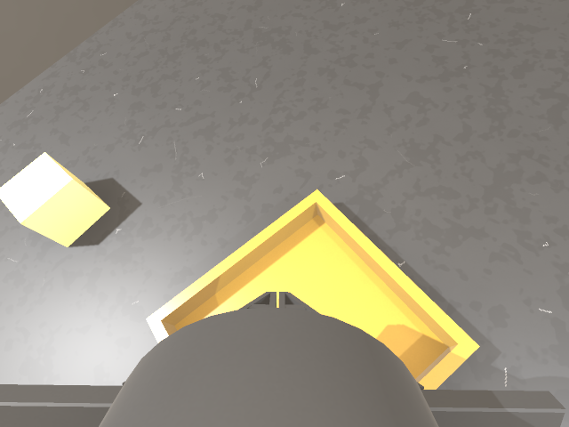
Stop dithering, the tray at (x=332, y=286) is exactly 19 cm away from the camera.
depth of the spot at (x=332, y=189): 22 cm
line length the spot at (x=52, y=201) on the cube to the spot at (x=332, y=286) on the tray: 18 cm
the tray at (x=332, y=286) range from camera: 19 cm
